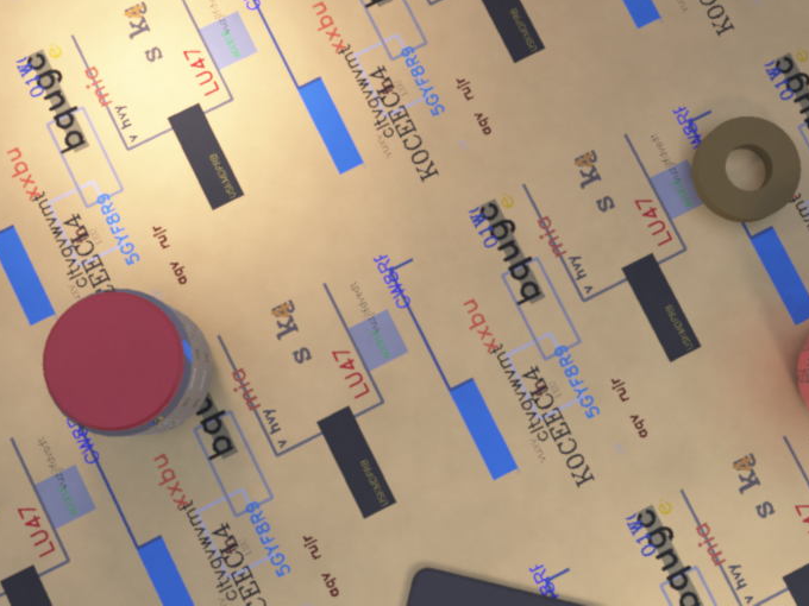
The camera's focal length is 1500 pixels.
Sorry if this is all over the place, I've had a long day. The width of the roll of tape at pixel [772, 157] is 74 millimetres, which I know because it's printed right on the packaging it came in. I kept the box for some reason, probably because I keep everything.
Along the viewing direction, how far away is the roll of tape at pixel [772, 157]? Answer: 1007 millimetres
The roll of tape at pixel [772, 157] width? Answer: 74 millimetres
